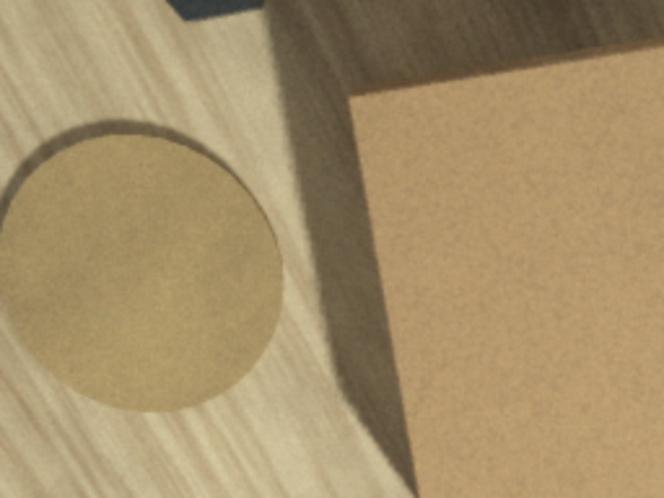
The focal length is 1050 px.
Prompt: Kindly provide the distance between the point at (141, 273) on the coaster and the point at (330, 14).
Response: roughly 11.4 centimetres

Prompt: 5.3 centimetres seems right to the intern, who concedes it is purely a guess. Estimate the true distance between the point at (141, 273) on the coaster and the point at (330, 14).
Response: roughly 11.4 centimetres

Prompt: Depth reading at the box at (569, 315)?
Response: roughly 32.2 centimetres

